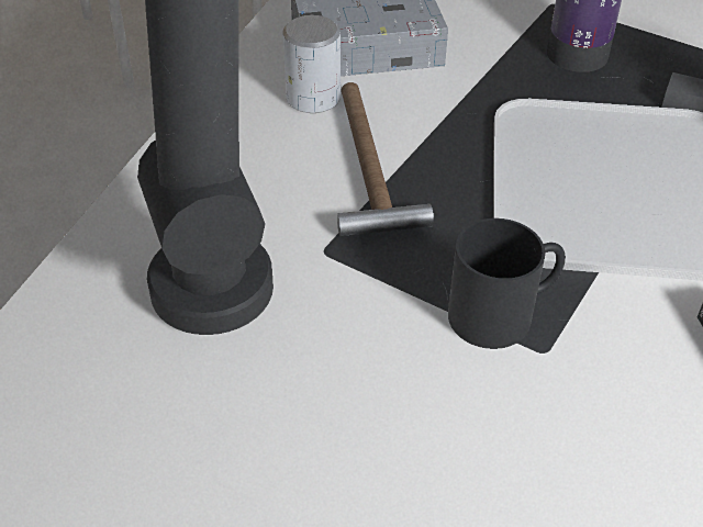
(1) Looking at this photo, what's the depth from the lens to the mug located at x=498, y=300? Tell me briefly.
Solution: Maybe 0.969 m.
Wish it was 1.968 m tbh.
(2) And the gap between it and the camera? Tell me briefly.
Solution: Roughly 0.969 m.
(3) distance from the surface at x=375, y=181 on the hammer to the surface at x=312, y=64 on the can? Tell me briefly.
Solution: Estimated: 0.191 m.
